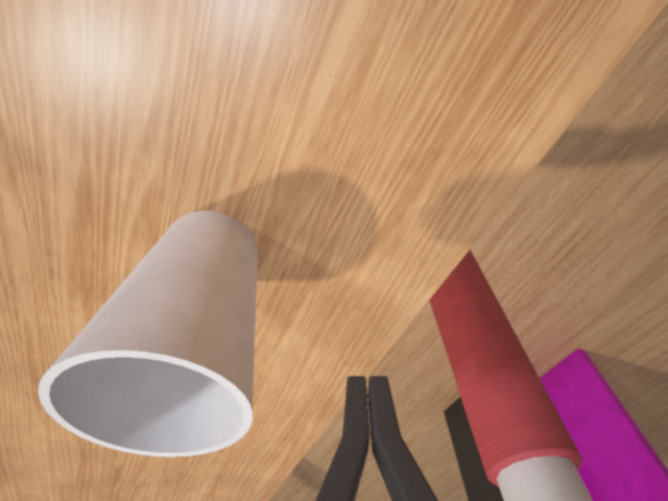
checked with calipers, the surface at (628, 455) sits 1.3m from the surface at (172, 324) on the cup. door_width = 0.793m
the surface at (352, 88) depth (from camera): 0.111m.
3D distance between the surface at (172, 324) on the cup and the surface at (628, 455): 1.3m.
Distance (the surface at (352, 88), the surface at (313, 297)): 0.091m.
